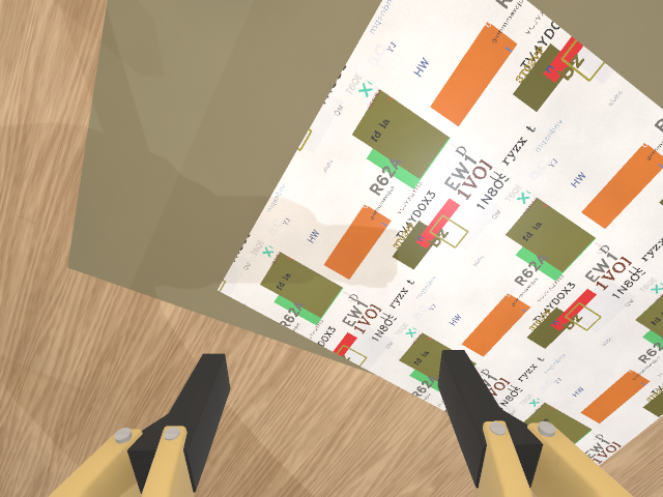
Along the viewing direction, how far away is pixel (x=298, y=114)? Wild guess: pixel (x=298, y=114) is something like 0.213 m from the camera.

About 0.19 m.

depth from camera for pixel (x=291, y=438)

Roughly 0.271 m.

